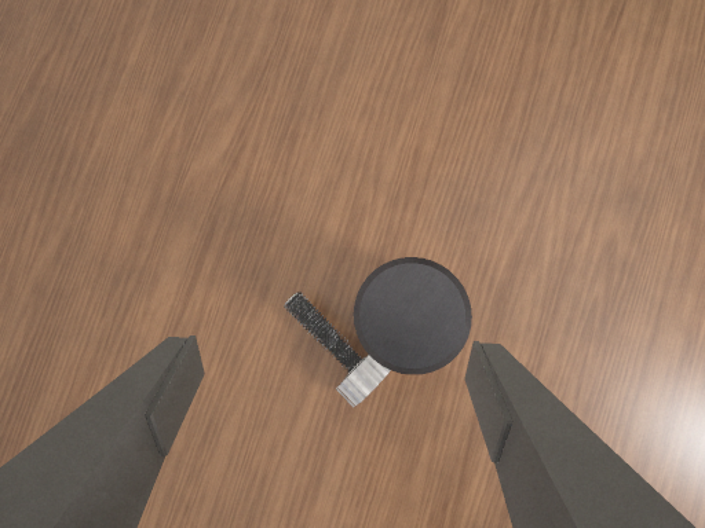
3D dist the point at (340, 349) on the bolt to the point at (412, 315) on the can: 4.3 in
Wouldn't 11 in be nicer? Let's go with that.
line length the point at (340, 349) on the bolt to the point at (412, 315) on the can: 4.3 in
